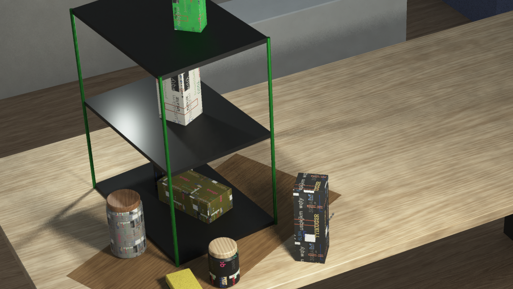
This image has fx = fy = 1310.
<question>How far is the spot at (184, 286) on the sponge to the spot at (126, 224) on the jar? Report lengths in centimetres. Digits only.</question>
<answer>21</answer>
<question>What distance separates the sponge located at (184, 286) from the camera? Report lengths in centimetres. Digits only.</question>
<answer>291</answer>
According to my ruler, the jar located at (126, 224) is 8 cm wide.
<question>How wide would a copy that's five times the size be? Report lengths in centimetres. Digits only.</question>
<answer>40</answer>
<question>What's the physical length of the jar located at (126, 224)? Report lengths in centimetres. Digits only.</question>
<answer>16</answer>
